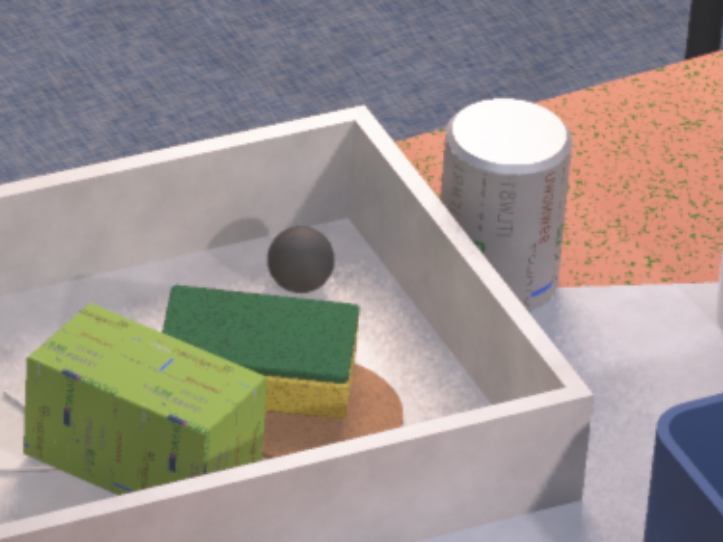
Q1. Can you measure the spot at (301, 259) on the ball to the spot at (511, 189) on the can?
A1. 0.13 m.

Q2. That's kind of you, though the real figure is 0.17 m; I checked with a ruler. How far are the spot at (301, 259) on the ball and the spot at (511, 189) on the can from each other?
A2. 0.17 m.

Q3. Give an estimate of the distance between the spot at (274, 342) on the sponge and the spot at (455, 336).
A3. 0.15 m.

